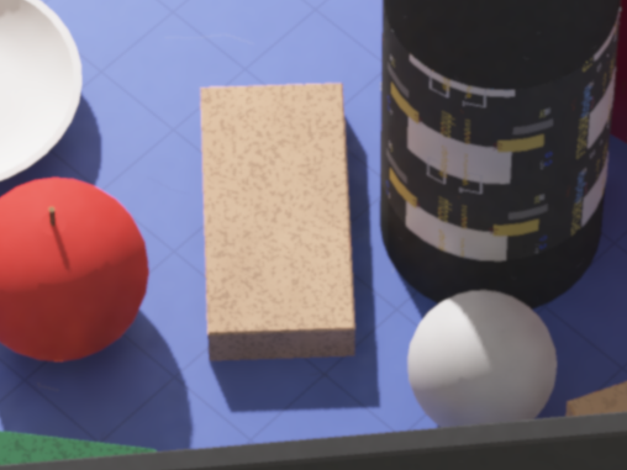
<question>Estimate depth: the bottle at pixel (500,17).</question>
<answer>1.76 m</answer>
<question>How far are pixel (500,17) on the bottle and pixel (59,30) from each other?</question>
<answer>0.28 m</answer>
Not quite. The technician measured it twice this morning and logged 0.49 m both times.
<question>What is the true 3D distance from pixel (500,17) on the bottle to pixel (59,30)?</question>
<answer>0.49 m</answer>
